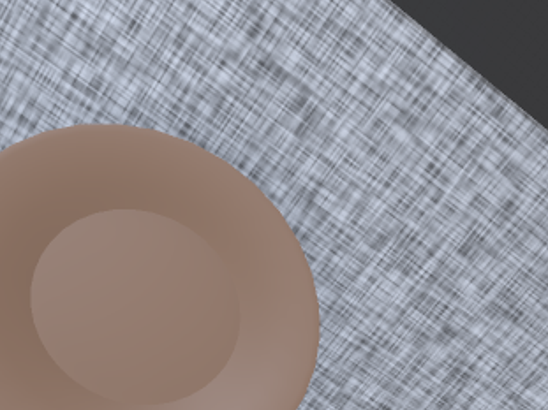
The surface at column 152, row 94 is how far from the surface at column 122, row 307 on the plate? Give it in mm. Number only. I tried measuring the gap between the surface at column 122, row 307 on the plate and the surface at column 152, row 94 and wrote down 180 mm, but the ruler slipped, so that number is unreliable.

90

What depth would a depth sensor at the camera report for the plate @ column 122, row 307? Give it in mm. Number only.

280

